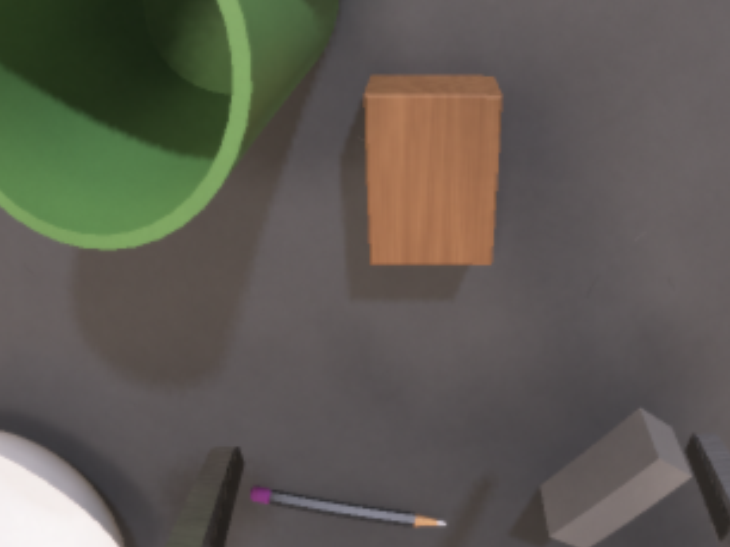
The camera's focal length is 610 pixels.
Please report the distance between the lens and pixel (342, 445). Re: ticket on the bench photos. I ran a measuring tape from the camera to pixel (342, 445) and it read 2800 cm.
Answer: It looks closer to 26.9 cm, so I'd double-check that 2800 cm.
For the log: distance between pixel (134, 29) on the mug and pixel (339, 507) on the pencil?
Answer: 23.1 cm
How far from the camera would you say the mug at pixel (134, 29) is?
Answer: 16.6 cm
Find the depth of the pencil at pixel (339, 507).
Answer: 28.7 cm
